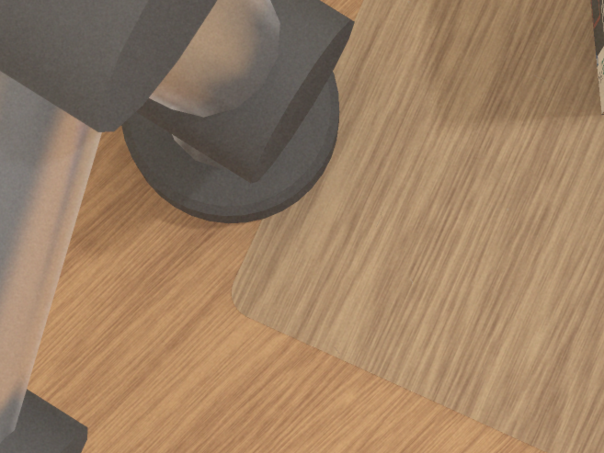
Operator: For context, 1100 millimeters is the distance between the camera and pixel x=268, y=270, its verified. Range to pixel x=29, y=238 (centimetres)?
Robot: 60.6
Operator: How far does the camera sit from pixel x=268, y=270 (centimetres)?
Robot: 110
